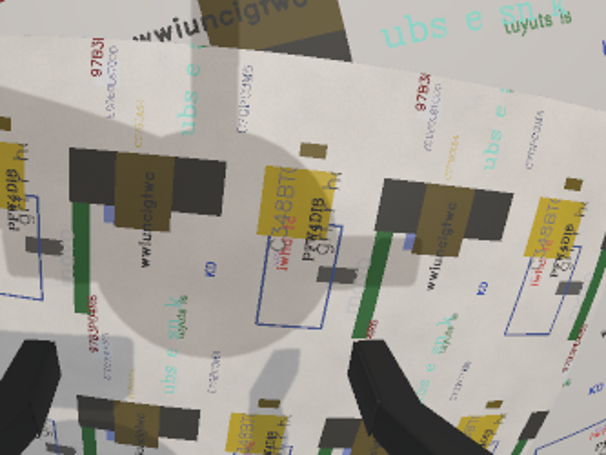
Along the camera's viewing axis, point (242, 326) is 198 millimeters out.
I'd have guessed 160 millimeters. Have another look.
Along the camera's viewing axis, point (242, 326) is 198 millimeters out.
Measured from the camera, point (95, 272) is 182 millimeters away.
